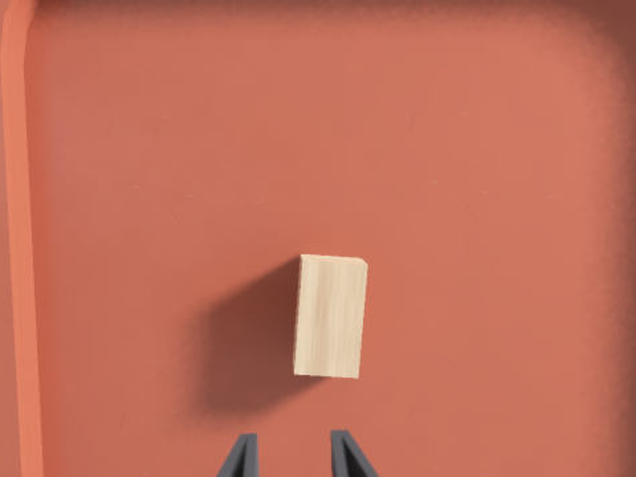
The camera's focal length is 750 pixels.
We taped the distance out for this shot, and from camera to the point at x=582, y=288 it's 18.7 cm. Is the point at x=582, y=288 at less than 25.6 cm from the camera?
Yep.

